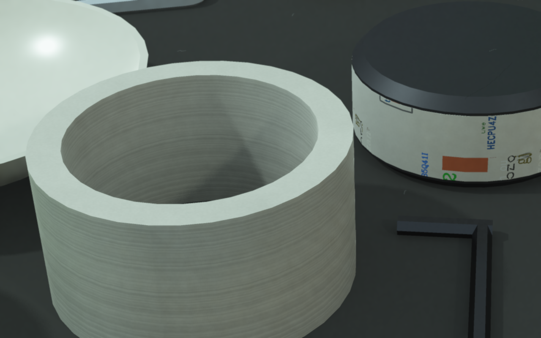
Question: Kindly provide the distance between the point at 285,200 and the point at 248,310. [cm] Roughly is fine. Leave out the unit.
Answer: 3

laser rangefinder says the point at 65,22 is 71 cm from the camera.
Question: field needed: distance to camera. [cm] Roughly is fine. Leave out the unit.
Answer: 71

